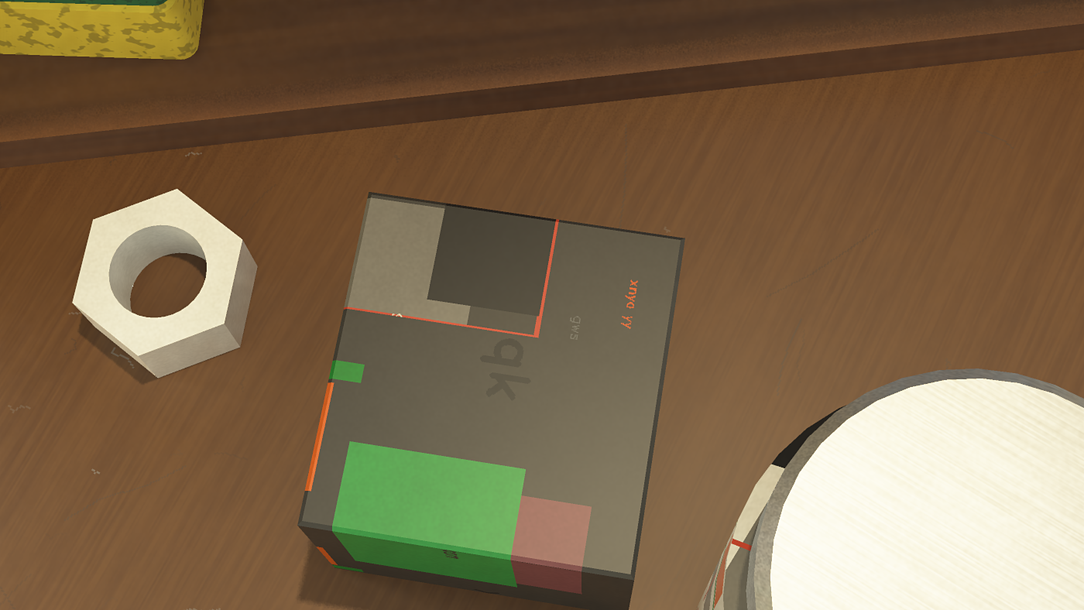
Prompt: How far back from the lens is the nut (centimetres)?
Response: roughly 35.3 cm

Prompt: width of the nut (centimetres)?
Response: roughly 4 cm

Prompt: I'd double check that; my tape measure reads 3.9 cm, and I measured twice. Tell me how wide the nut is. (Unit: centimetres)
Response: 3.9 cm

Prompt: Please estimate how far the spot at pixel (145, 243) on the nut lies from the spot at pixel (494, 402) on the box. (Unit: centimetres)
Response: roughly 9.5 cm

